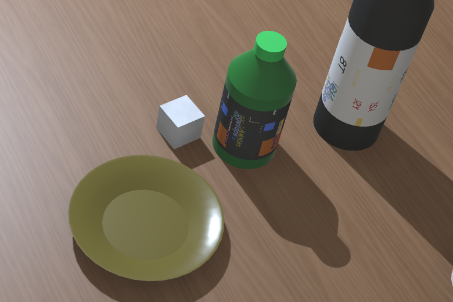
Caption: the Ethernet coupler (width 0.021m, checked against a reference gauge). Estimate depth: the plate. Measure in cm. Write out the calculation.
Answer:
Actual size ≈ 15.1 cm
Endpoints: (68, 218), (223, 218)
Apparent size = 223 - 68 = 155 px
Focal length ≈ 920 px
Depth = focal length * actual size / apparent size = 920 * 15.1 / 155 = 89.6 cm
